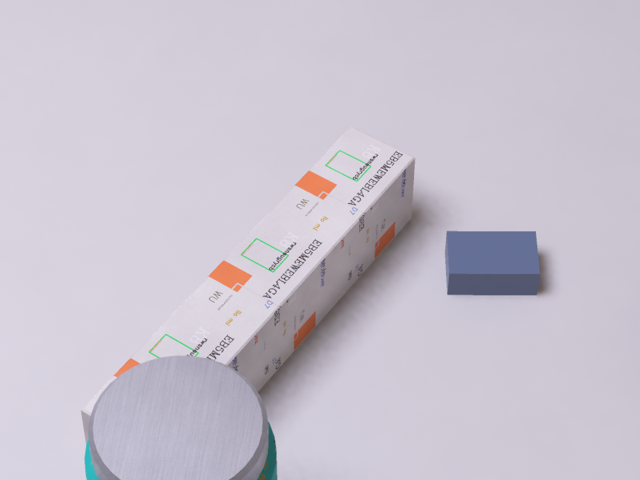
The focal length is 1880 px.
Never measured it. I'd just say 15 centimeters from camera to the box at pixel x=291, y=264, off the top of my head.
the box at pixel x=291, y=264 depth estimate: 84 centimeters.
